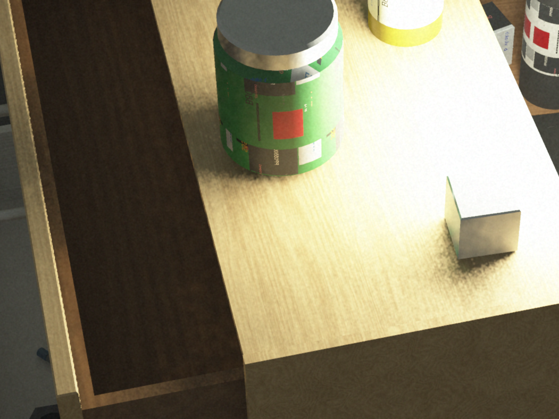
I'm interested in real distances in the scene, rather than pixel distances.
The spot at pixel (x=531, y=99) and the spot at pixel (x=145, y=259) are 52.4 cm apart.
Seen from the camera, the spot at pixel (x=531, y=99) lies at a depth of 155.1 cm.
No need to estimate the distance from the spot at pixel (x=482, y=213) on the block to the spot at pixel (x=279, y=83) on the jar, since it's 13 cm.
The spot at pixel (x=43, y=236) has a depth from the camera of 101.4 cm.
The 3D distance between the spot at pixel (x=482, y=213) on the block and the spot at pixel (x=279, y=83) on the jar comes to 13 cm.
